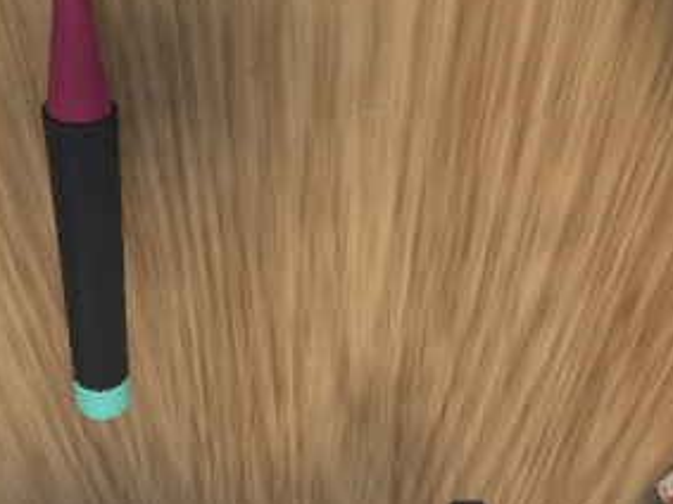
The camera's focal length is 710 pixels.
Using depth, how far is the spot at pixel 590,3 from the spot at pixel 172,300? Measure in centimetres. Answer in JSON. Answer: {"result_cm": 9.4}
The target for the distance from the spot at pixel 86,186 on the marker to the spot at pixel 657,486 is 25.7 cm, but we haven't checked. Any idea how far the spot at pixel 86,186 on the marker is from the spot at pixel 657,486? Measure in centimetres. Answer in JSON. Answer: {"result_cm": 17.9}
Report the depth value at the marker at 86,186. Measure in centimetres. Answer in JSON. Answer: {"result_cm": 12.2}
